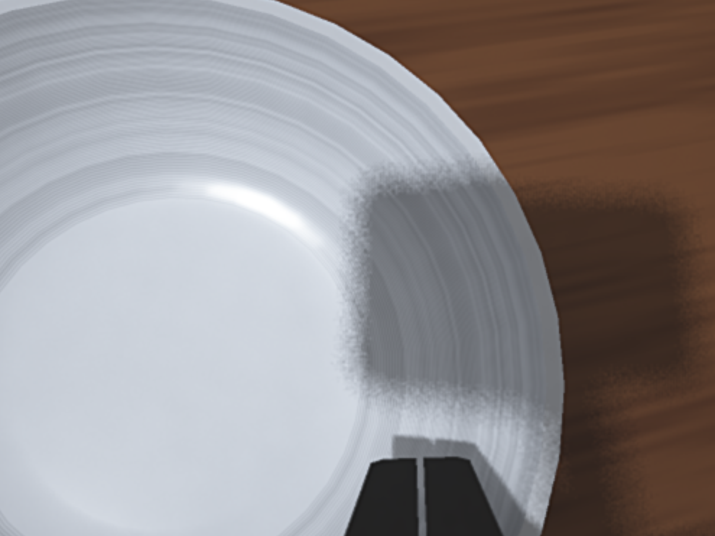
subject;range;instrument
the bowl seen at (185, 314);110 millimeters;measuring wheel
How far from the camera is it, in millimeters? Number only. 110
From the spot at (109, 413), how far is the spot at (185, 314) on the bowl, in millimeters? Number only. 18
